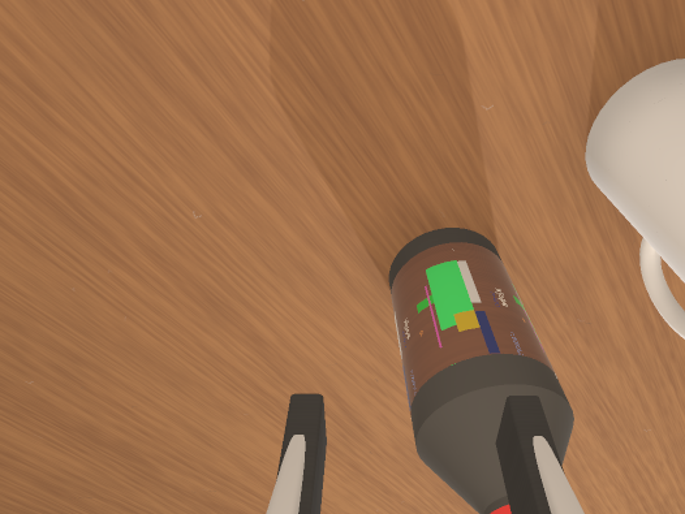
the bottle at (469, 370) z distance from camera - 8 inches.
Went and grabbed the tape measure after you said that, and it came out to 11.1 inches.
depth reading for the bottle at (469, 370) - 11.1 inches.
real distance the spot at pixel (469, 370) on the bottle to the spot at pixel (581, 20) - 9 inches.
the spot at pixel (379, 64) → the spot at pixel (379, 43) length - 0.5 inches.
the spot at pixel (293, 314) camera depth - 17.5 inches.
